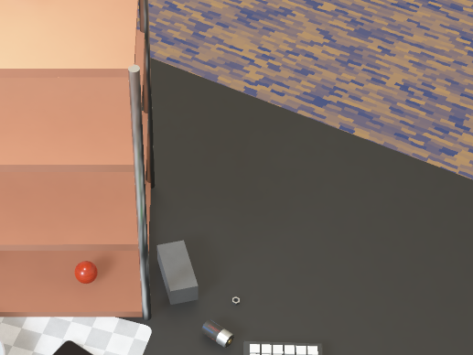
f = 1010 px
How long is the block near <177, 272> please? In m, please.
0.11 m.

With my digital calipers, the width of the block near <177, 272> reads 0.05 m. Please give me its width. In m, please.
It's 0.05 m.

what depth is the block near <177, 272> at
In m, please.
1.65 m.

